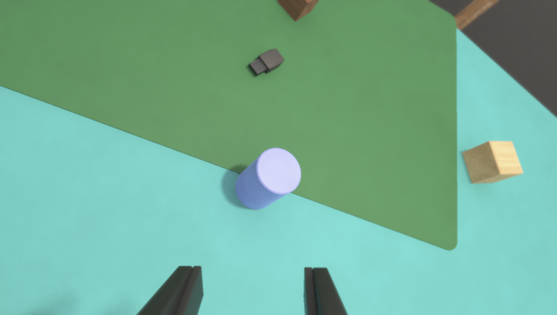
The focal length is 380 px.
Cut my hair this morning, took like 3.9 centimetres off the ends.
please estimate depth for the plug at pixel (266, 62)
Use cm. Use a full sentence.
The plug at pixel (266, 62) is at a depth of 33.2 centimetres.
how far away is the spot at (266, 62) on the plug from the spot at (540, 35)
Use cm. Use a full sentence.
A straight line from the spot at (266, 62) on the plug to the spot at (540, 35) would be 268.4 centimetres long.
